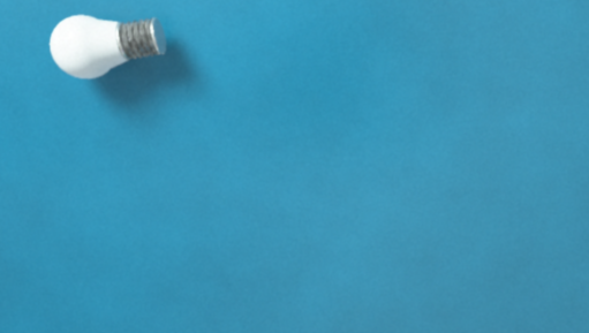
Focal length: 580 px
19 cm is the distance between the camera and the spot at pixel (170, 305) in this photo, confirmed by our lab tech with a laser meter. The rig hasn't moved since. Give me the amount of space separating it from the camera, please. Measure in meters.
0.19
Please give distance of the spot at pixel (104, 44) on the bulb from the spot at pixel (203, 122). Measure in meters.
0.034
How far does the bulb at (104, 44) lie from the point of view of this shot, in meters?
0.149
